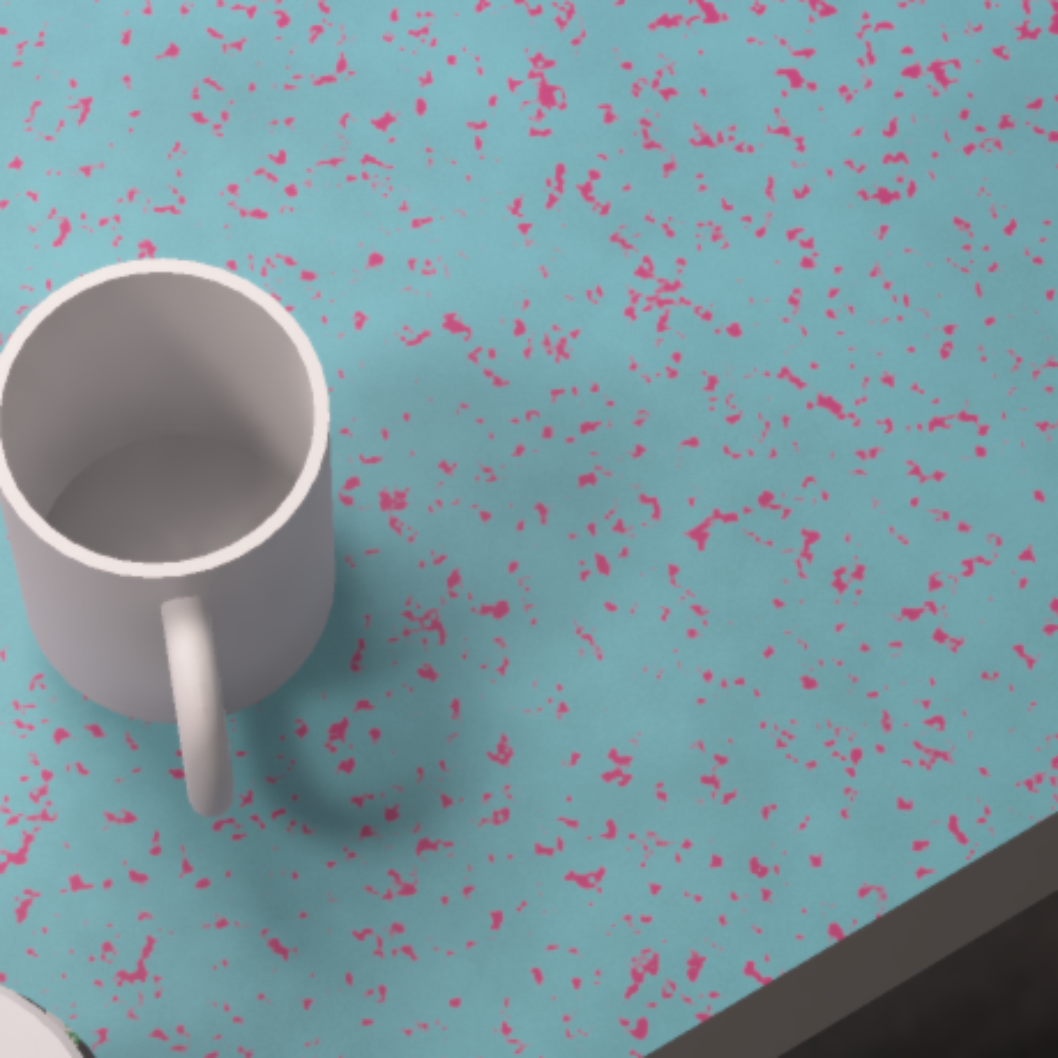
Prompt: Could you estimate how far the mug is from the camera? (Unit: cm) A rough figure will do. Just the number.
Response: 100

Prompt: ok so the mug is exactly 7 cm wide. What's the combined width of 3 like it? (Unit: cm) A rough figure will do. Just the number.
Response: 21

